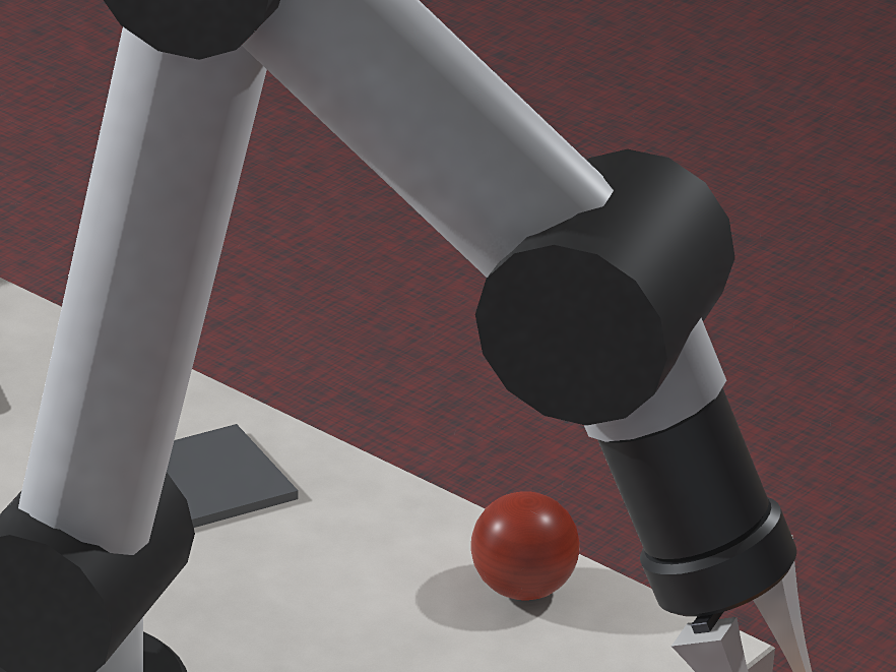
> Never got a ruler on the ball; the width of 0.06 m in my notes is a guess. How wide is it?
0.07 m, roughly.
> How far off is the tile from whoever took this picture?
2.37 m or so.
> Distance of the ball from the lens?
The camera is 2.23 m from the ball.
